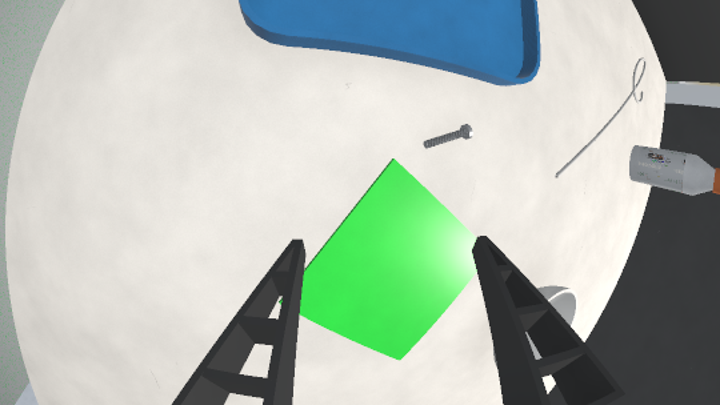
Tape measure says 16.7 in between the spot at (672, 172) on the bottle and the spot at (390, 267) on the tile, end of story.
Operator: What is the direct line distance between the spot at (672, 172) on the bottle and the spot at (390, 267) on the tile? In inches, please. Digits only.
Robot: 16.7
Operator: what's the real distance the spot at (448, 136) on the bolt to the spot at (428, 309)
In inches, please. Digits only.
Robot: 5.5
